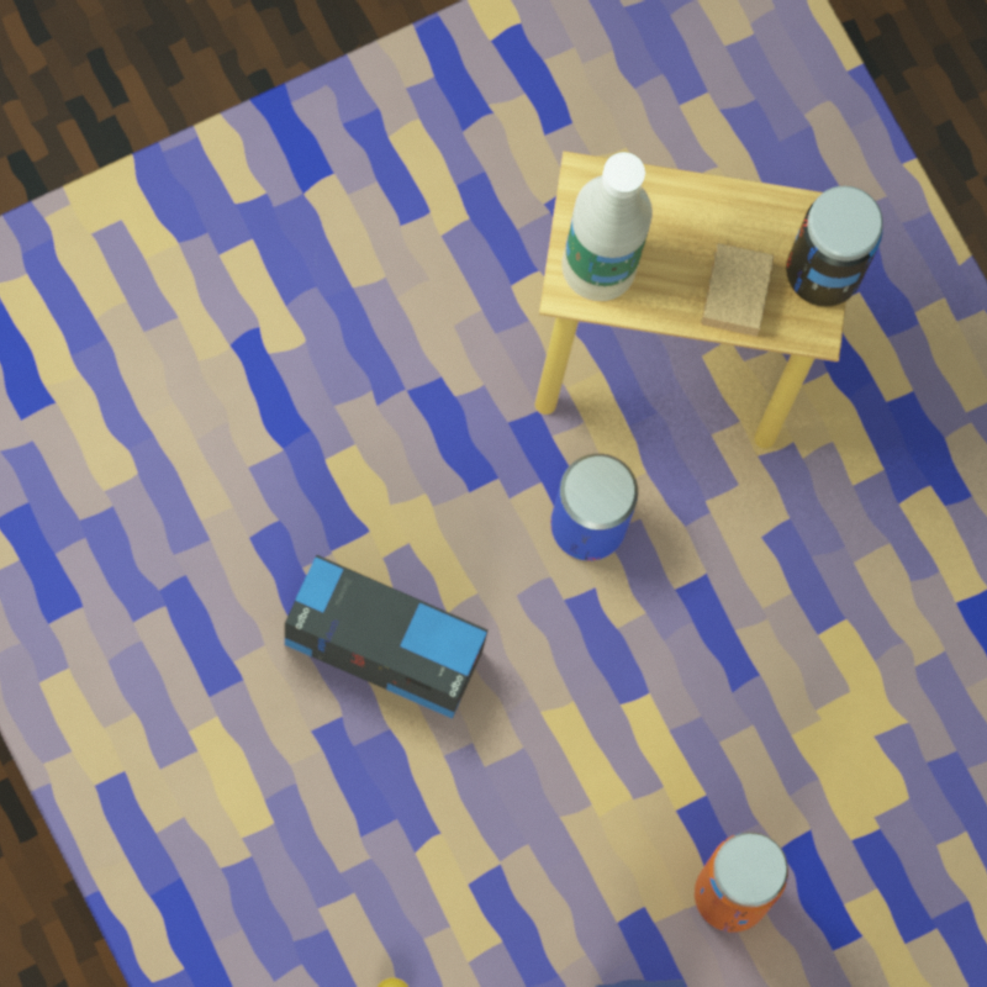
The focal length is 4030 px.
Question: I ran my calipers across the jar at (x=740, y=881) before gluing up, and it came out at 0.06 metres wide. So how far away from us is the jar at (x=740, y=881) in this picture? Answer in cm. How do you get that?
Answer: Actual span = 6.0 cm (given)
Endpoints: (711, 857), (771, 906)
Apparent span = sqrt((771 - 711)^2 + (906 - 857)^2) = 77 px
Distance from the camera = focal length * actual span / apparent span = 4030 * 6.0 / 77 = 314.0 cm
